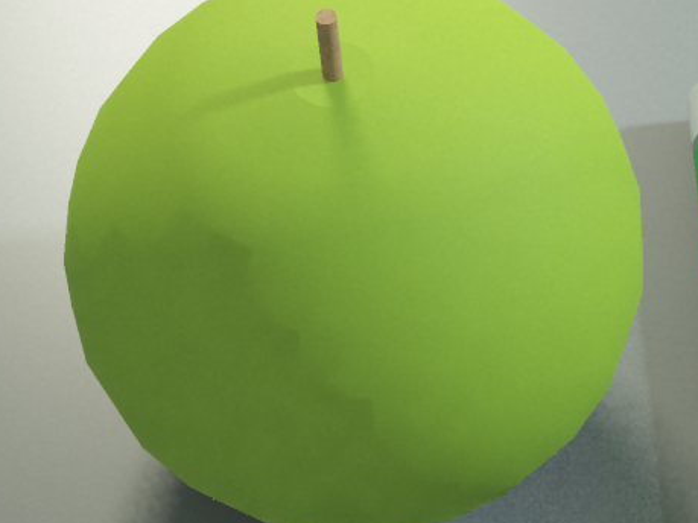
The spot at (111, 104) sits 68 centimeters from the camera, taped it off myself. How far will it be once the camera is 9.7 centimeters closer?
It works out to 58.3 centimeters.
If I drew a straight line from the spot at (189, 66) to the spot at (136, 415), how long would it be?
It comes to 4.3 centimeters.
